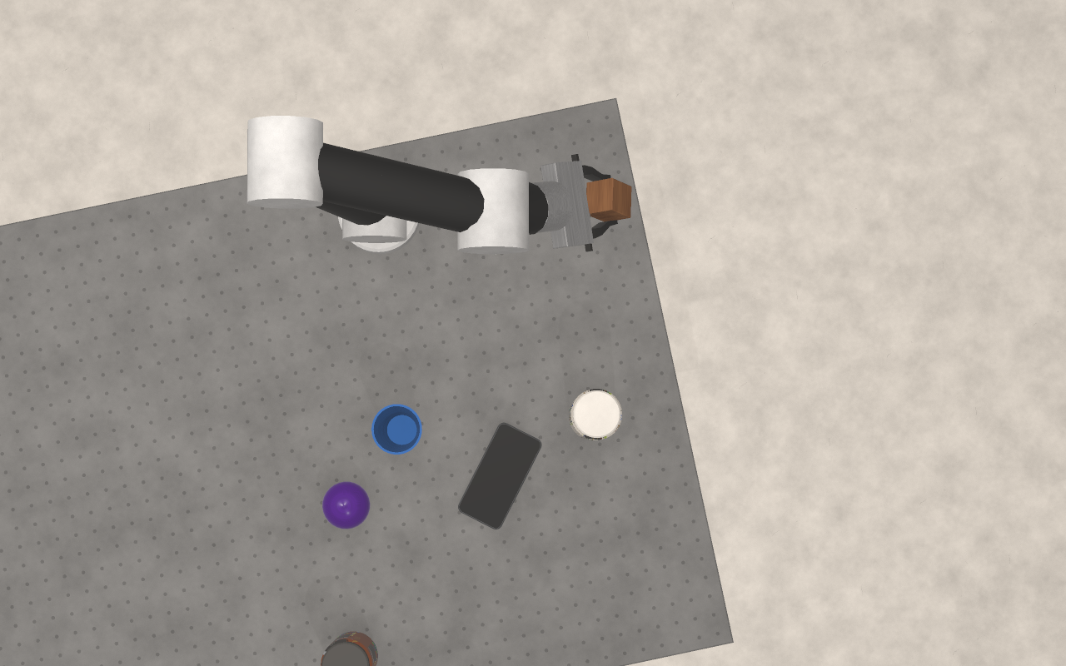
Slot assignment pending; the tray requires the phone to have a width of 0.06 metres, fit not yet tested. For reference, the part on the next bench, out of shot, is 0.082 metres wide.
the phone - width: 0.07 metres.
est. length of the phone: 0.14 metres.
